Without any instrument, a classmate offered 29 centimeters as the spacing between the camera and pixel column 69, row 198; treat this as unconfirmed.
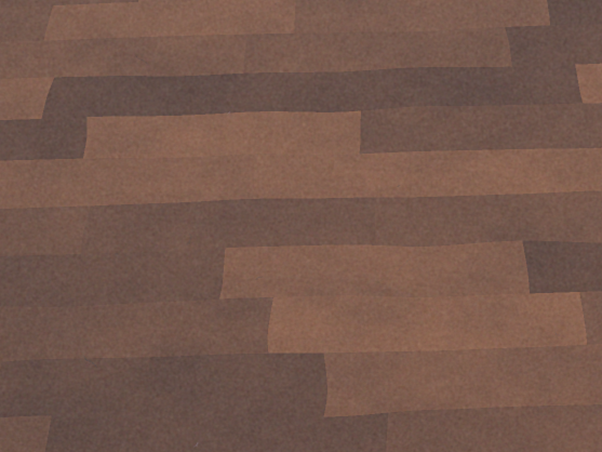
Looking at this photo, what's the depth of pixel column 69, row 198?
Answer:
approximately 139 centimeters
